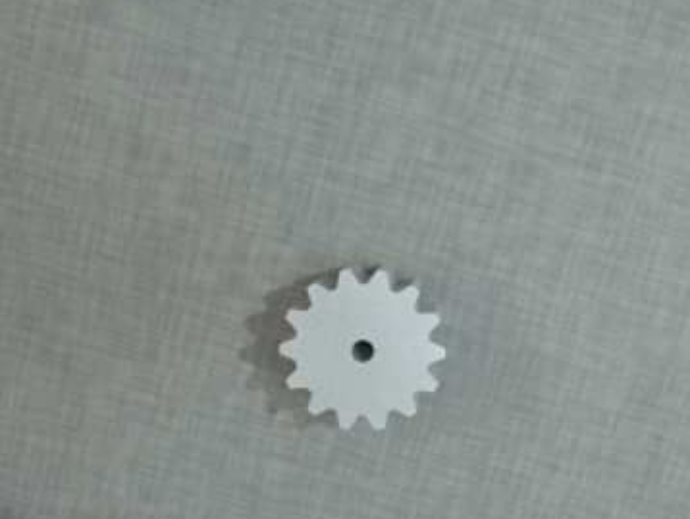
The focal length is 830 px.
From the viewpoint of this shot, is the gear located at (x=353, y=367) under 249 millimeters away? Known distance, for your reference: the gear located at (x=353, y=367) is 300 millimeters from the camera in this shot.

No

